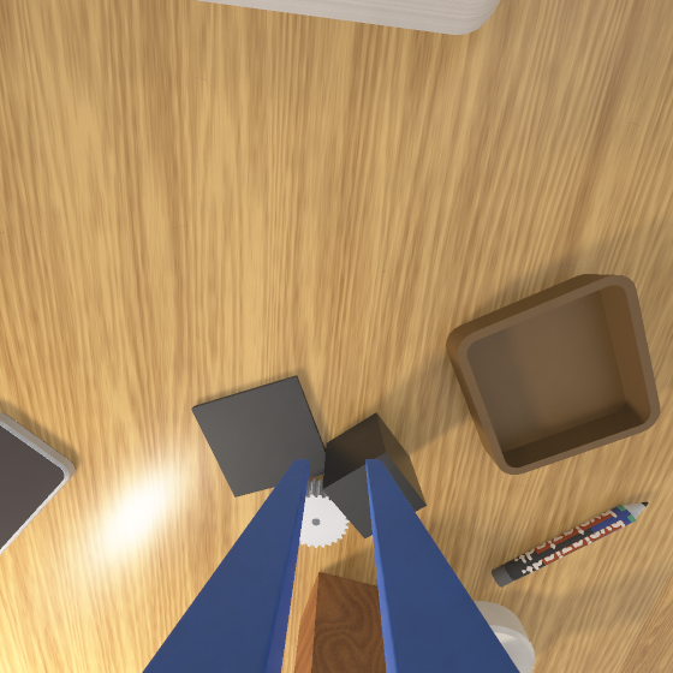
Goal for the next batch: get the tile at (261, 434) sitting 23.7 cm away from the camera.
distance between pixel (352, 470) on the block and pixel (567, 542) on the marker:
19.7 cm
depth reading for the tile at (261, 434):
20.5 cm
